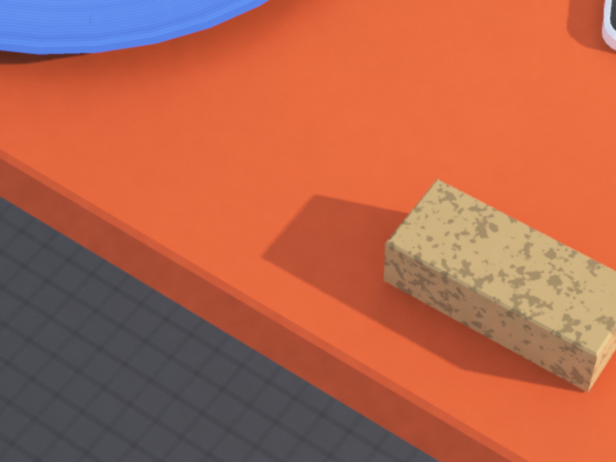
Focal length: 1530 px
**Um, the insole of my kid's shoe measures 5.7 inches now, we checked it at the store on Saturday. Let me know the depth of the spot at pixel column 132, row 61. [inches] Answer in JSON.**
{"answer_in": 21.6}

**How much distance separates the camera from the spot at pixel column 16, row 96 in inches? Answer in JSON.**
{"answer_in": 21.3}

